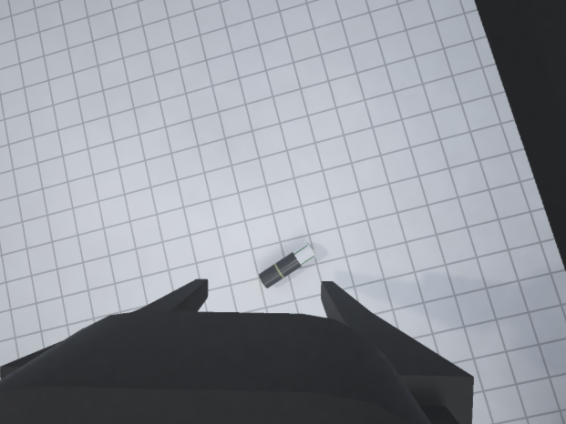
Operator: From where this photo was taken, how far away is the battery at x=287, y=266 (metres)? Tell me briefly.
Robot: The camera is separated from the battery at x=287, y=266 by 0.214 meters.
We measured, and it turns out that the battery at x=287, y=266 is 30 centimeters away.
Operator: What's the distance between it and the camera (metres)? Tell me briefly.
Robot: The battery at x=287, y=266 has a depth from the camera of 0.3 meters.
